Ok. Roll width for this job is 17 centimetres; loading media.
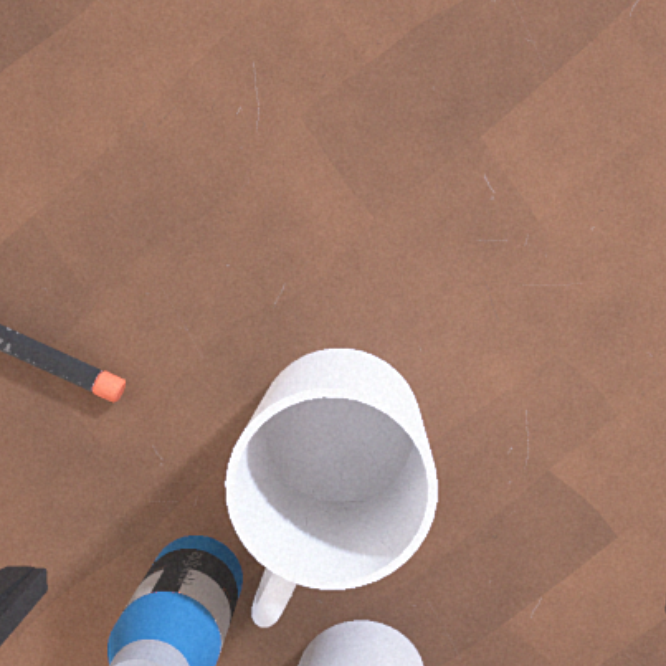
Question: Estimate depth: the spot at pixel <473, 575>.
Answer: 35.3 centimetres.

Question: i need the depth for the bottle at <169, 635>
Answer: 28 centimetres.

